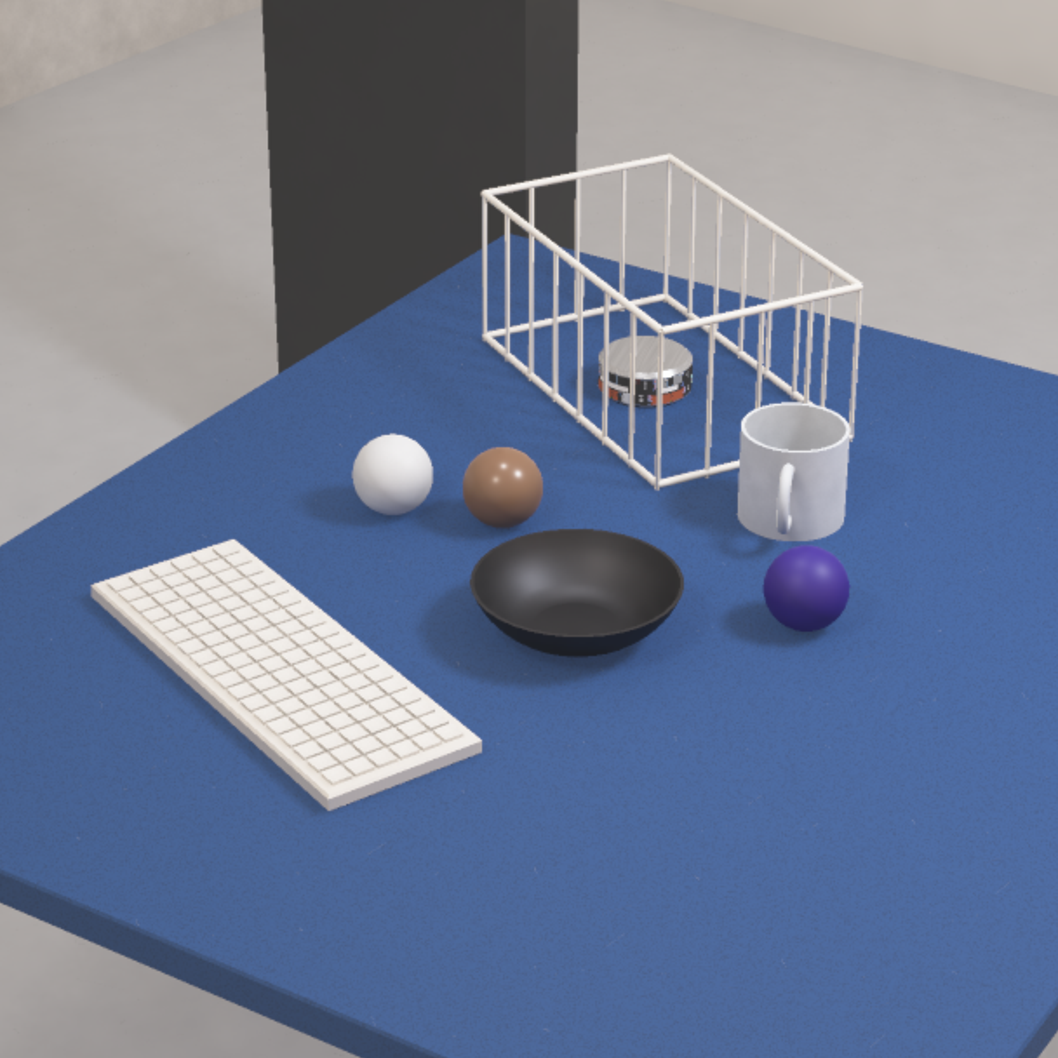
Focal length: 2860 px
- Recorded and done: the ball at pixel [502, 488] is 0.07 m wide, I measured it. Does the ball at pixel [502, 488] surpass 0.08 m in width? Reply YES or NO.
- NO.
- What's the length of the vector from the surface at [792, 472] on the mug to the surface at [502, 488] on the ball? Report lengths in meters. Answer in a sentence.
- Between the surface at [792, 472] on the mug and the surface at [502, 488] on the ball, the distance is 0.26 m.
